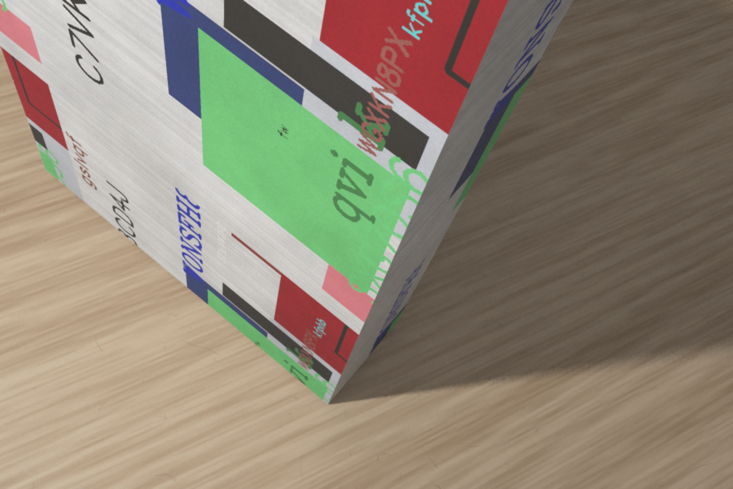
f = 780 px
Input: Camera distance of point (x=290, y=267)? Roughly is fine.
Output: 29 cm
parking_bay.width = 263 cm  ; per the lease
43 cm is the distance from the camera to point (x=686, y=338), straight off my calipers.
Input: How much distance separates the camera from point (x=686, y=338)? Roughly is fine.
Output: 43 cm
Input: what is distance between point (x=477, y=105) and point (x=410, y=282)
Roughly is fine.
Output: 15 cm
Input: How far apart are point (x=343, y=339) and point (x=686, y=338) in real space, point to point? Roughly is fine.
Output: 22 cm
